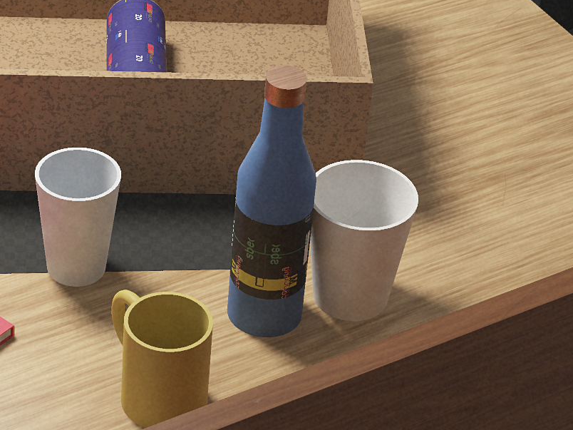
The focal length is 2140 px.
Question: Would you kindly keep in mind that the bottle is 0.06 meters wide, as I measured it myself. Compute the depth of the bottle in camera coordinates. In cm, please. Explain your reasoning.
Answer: Actual size = 6.0 cm (as stated)
Opposite edges: (236, 198), (313, 204)
Size in the image = sqrt((313 - 236)**2 + (204 - 198)**2) = 77 px
Depth = focal length * actual size / size in the image = 2140 * 6.0 / 77 = 166.8 cm
